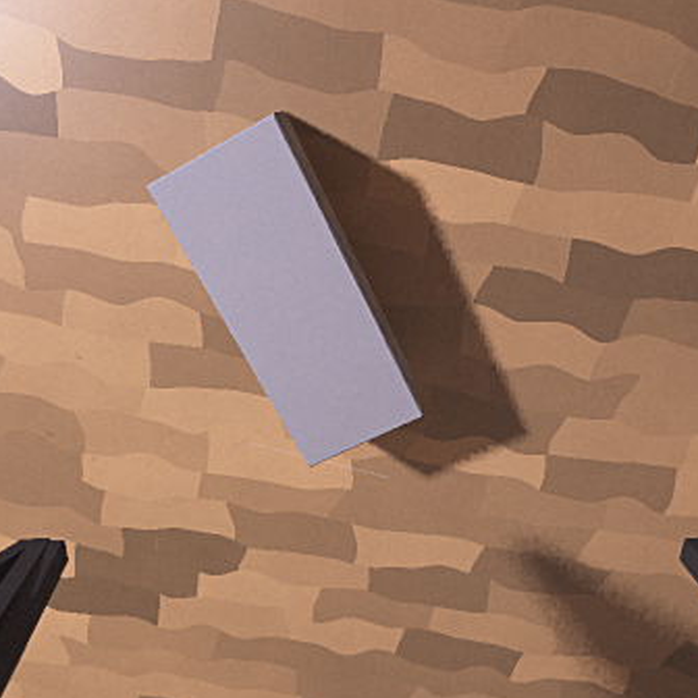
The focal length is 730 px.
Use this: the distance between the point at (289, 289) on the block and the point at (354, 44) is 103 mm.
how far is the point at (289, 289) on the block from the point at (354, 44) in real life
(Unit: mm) 103 mm
